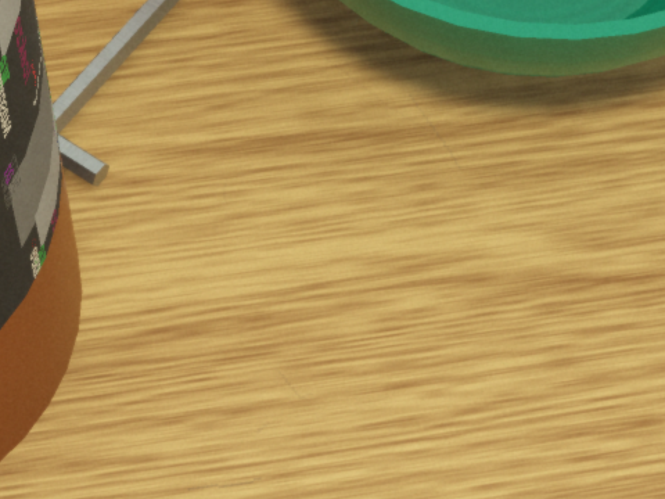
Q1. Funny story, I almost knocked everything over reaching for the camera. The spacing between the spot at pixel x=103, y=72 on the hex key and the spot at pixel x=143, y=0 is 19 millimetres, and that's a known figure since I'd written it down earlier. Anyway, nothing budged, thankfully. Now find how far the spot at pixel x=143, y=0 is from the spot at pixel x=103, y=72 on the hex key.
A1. 19 millimetres.

